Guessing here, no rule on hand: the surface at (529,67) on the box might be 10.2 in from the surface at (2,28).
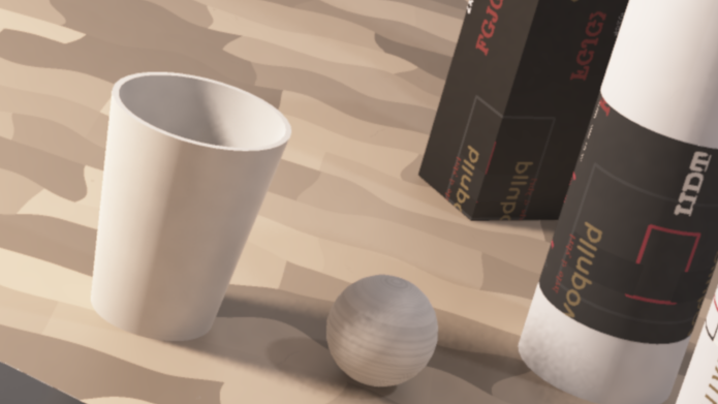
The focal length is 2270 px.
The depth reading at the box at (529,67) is 53.5 in.
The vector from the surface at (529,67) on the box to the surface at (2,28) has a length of 14 in.
